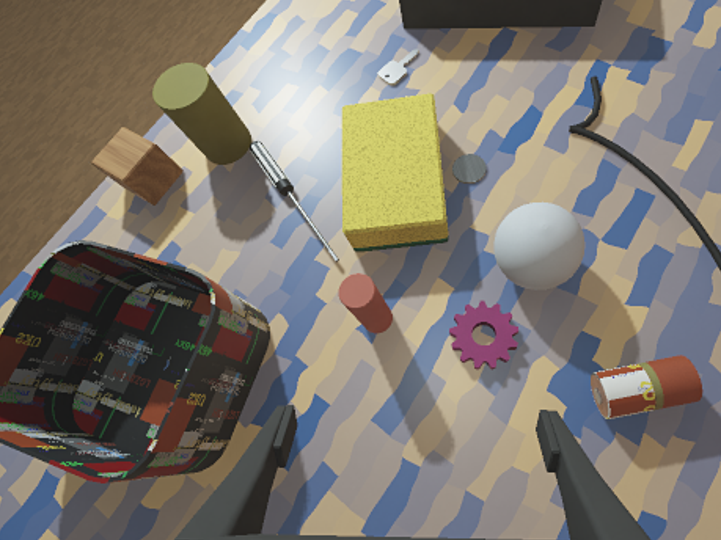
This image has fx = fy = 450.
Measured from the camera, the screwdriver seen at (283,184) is 0.342 meters away.
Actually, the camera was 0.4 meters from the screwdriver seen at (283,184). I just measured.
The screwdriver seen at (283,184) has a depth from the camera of 0.4 meters.
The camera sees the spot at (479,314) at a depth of 0.321 meters.
